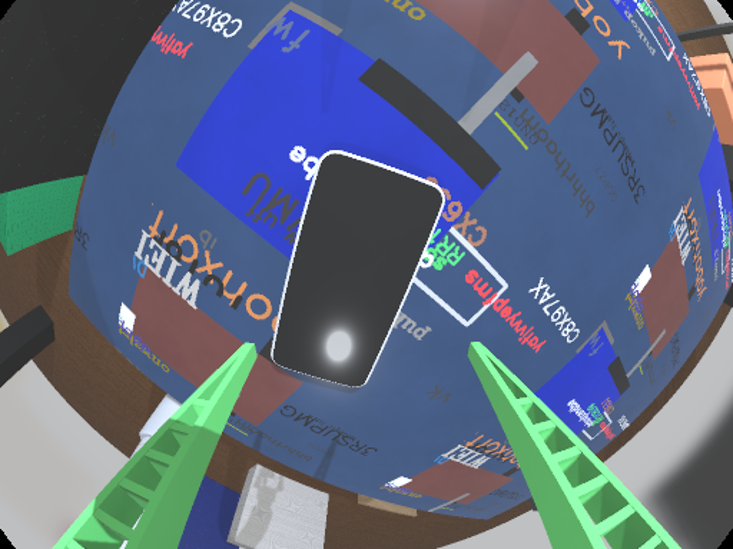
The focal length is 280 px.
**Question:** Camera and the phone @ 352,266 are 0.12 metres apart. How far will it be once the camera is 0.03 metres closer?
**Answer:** That comes to 0.09 metres.

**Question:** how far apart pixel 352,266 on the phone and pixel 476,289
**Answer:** The distance from pixel 352,266 on the phone to pixel 476,289 is 0.062 metres.

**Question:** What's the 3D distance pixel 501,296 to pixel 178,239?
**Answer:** Going straight from pixel 501,296 to pixel 178,239 covers 0.171 metres.

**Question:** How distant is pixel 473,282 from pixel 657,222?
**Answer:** The distance from pixel 657,222 to pixel 473,282 is 0.154 metres.

